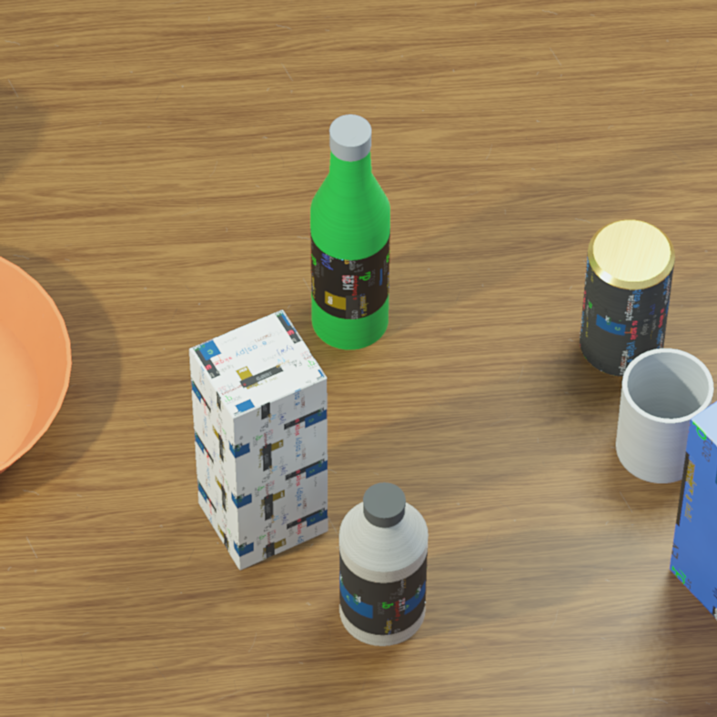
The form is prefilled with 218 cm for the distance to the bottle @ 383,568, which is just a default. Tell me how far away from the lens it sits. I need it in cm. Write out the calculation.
Real span ≈ 6.2 cm
Edge pixels: (339, 564), (426, 564)
Span in the image = 426 − 339 = 87 px
Focal length ≈ 3480 px
Depth = focal length × real span ÷ span in the image = 3480 × 6.2 ÷ 87 = 248.0 cm
